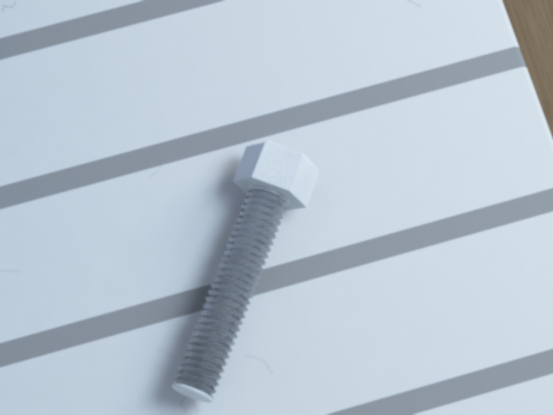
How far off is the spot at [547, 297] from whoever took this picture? 60.3 cm or so.
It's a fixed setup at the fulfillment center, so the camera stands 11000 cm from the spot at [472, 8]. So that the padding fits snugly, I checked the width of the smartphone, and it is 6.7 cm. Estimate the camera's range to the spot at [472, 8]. I think there's been a mix-up: it looks like 63.5 cm, not 11000 cm.
